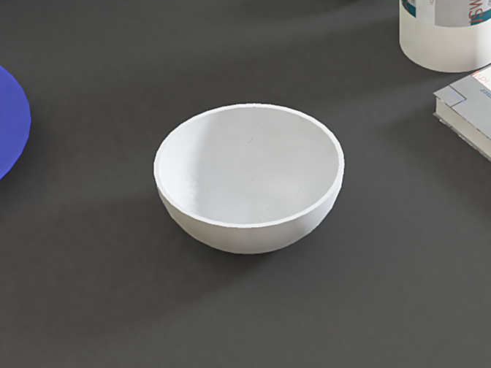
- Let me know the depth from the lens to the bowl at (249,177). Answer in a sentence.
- The scene depth at the bowl at (249,177) is 1.6 m.
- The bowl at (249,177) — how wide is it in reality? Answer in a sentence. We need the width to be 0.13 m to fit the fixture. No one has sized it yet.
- Width-wise, the bowl at (249,177) comes in at 0.12 m.
